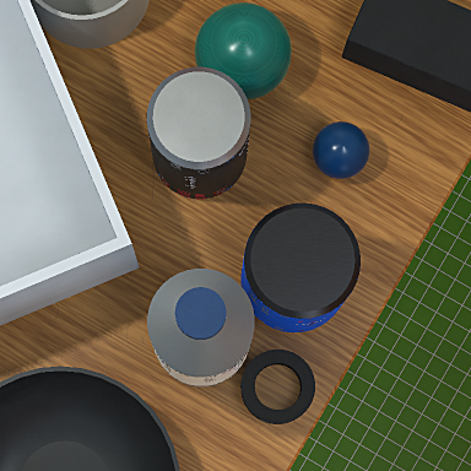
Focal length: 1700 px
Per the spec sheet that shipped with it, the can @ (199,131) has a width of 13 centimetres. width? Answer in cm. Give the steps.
Actual span: about 13.0 cm (given)
So the width is 13.0 cm.
